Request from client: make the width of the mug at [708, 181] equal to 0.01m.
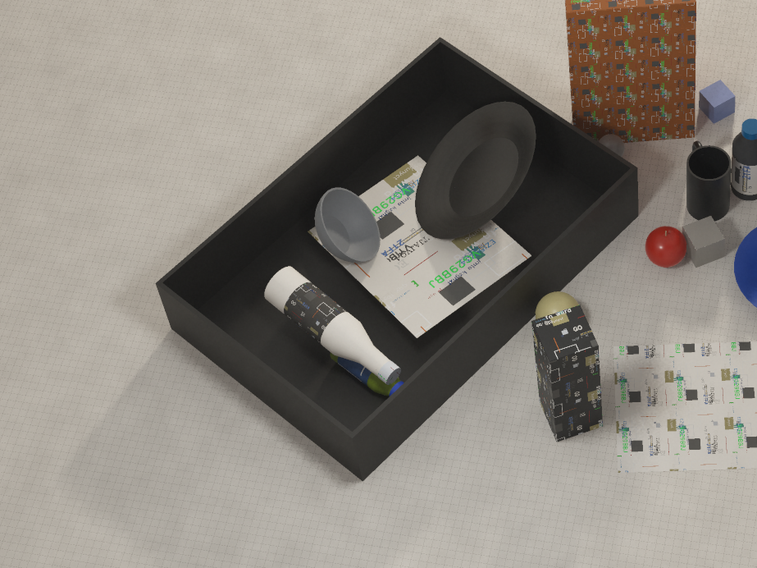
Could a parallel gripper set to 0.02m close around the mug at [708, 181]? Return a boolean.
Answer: False
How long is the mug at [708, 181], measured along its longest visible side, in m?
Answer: Around 0.11m, longest side.
